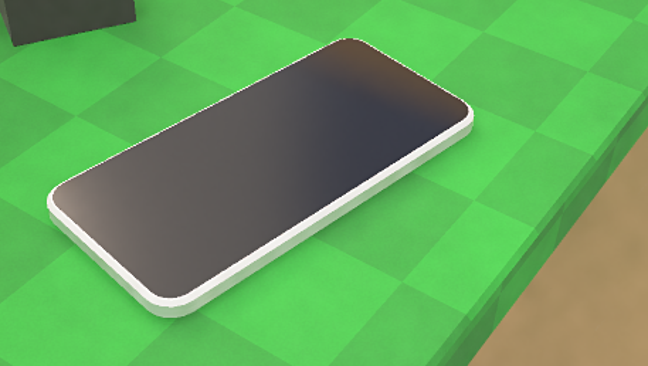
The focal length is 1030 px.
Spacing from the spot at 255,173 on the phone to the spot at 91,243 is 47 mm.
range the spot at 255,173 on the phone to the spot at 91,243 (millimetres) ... 47
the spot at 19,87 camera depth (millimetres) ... 308
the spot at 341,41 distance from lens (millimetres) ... 320
